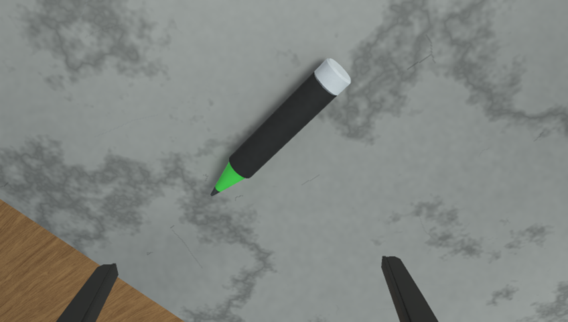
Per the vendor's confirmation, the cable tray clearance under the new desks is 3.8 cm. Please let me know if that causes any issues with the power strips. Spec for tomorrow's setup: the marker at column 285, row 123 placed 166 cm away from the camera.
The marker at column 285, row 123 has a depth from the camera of 22 cm.
